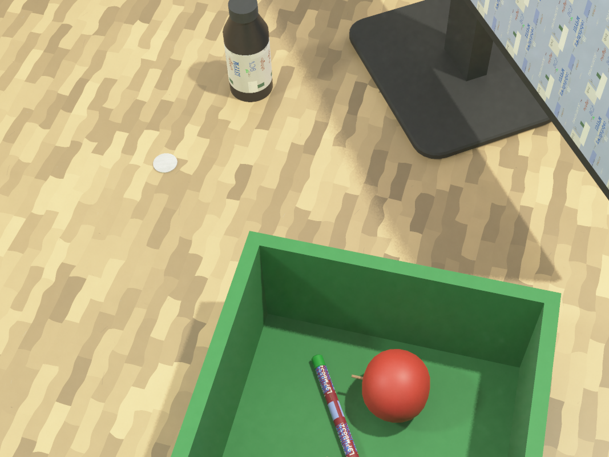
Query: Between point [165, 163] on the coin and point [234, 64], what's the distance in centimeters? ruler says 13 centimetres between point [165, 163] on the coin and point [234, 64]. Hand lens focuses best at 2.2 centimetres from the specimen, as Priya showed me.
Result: Straight line: 13 centimetres.
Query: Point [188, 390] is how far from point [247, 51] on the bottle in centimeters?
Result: It comes to 36.3 centimetres.
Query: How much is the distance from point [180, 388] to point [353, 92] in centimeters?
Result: Straight line: 39.8 centimetres.
